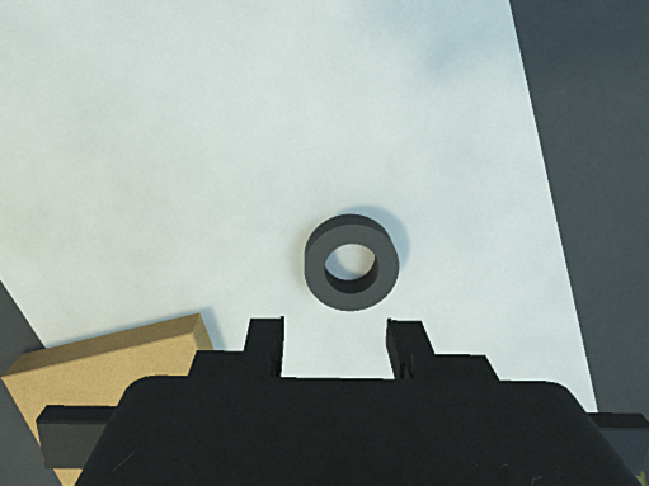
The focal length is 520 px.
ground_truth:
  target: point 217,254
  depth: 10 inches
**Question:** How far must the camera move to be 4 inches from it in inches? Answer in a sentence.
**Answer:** That would be 6 inches.

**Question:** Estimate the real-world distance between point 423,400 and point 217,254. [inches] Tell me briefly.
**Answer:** 7 inches

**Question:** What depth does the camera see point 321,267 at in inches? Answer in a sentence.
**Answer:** The camera is 10 inches from point 321,267.

